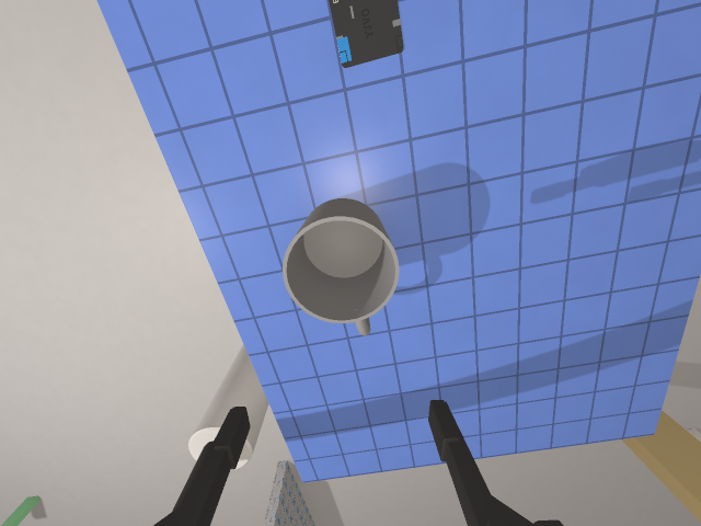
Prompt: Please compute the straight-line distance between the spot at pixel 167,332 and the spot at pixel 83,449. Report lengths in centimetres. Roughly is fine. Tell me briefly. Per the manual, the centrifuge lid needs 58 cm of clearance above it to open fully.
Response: About 115 cm, straight-line.

